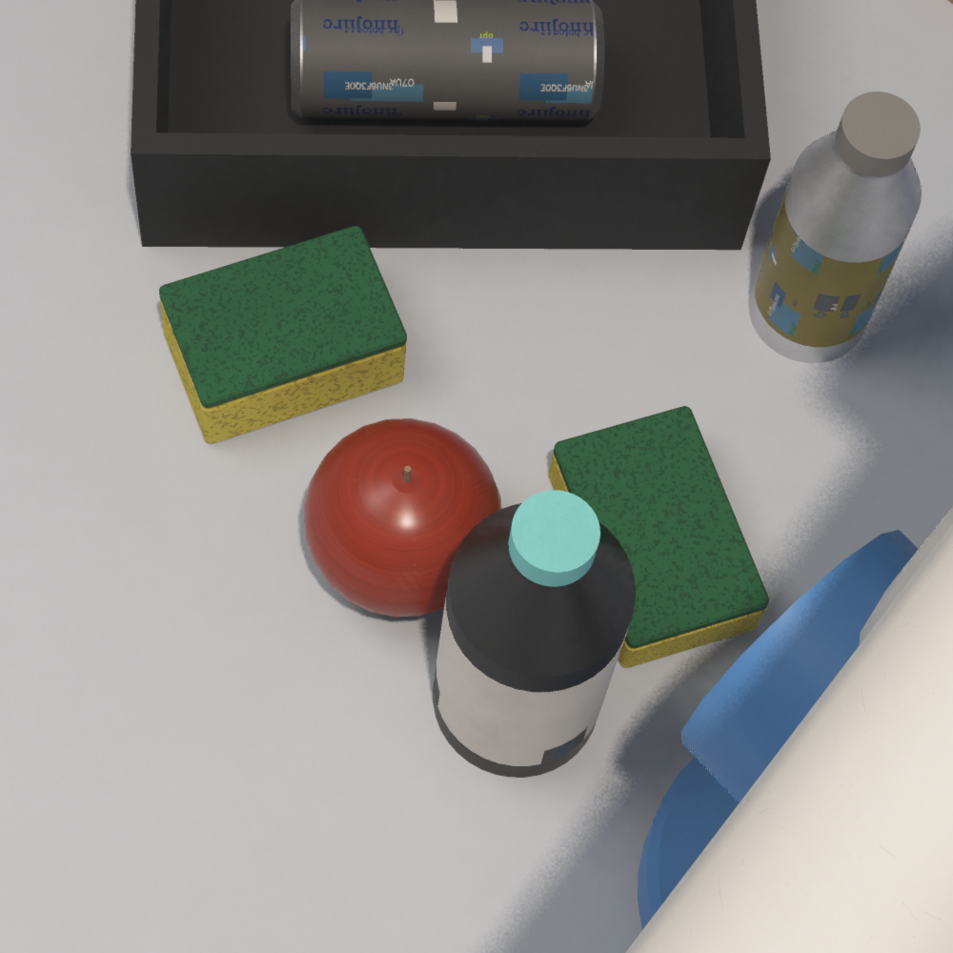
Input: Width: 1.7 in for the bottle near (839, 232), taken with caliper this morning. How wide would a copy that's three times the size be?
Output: 5.1 in
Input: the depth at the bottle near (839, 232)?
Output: 31.9 in
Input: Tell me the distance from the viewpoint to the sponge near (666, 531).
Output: 32.8 in
